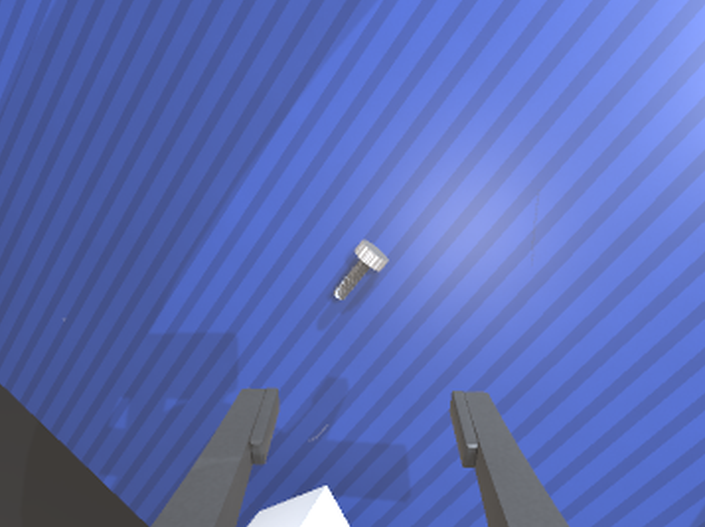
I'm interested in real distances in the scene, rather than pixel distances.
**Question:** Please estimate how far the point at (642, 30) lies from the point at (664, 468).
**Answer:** 14.2cm

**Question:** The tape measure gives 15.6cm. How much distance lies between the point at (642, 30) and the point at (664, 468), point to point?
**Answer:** 15.6cm

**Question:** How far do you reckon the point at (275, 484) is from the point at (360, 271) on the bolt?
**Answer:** 11.5cm

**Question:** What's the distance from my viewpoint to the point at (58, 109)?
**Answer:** 22.7cm

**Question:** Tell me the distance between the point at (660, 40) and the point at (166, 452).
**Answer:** 27cm

